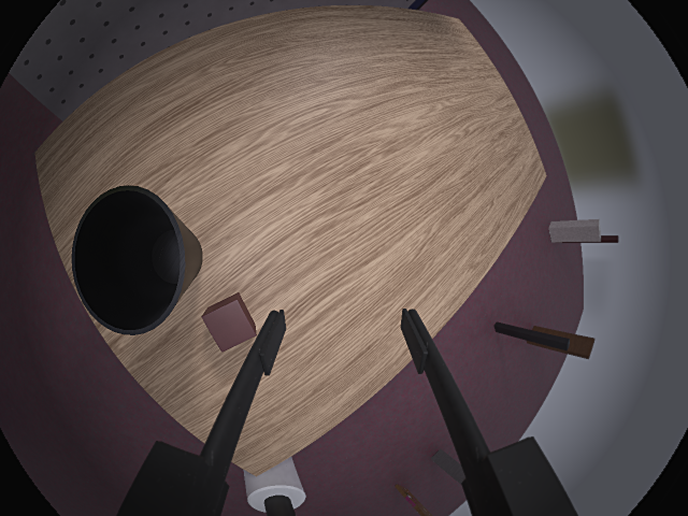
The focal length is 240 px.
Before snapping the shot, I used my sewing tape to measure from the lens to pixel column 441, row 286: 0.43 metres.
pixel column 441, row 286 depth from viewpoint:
0.43 metres.
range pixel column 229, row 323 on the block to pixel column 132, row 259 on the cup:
0.138 metres.
